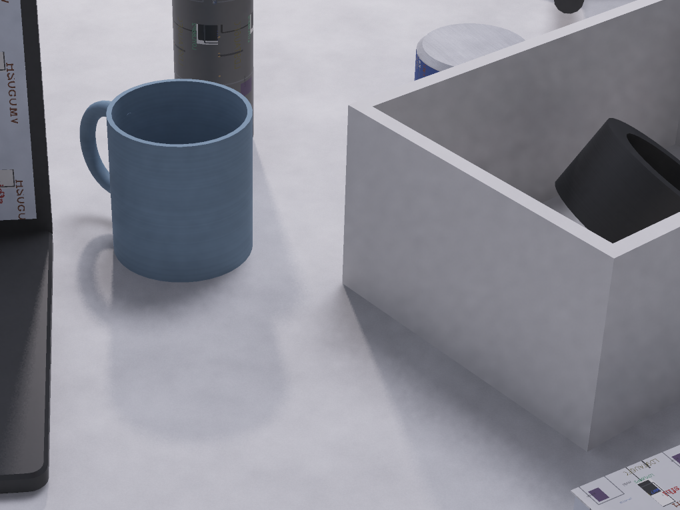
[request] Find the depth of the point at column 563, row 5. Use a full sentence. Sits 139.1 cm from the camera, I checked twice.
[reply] Relative to the camera, the point at column 563, row 5 sits at a depth of 139.1 cm.
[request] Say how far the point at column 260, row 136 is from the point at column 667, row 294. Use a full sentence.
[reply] The distance from the point at column 260, row 136 to the point at column 667, row 294 is 44.6 cm.
